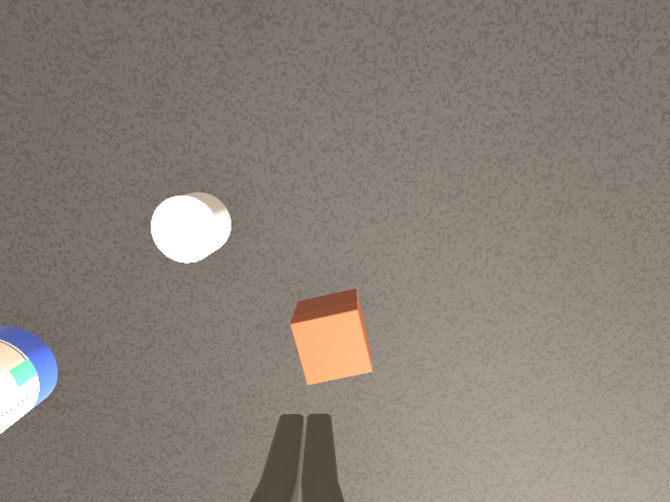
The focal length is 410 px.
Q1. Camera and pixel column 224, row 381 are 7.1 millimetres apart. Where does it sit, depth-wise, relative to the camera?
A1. That 7.1 millimetres doesn't fit this picture. I'd estimate 242 millimetres.

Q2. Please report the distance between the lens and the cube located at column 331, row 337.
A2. 198 millimetres

